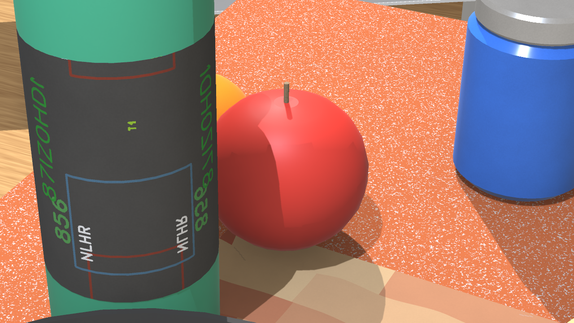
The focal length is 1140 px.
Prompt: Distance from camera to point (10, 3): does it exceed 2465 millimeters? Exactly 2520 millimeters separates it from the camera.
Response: yes

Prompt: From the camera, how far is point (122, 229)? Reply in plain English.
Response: The camera is 472 millimeters from point (122, 229).

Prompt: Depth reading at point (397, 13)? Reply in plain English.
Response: The depth is 857 millimeters.

